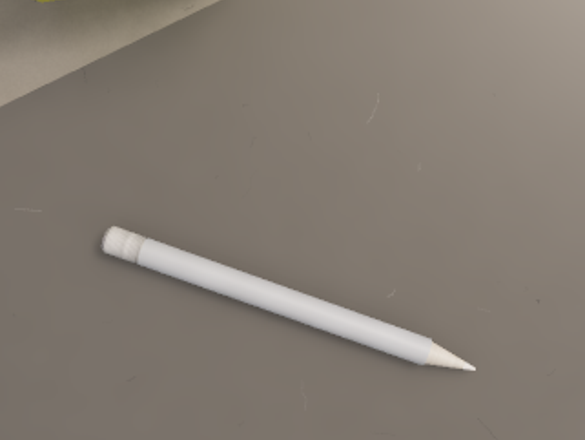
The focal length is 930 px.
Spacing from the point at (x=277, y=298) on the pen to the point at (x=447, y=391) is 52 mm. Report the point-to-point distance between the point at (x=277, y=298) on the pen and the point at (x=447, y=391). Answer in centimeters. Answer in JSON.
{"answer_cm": 5.2}
